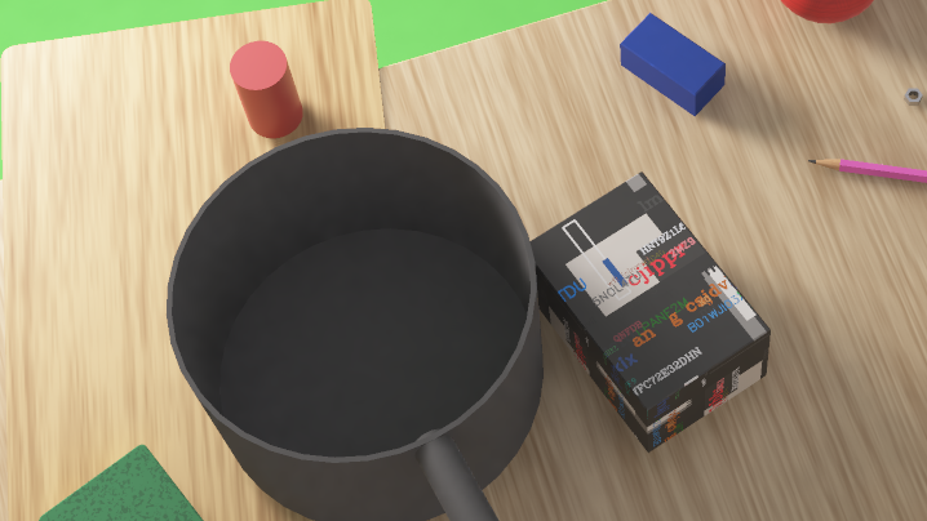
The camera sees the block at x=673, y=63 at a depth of 124 cm.
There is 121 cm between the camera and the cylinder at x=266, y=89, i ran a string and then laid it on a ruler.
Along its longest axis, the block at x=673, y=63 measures 6 cm.
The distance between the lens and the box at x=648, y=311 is 113 cm.
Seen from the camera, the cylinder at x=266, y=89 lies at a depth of 121 cm.
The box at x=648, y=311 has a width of 14 cm.
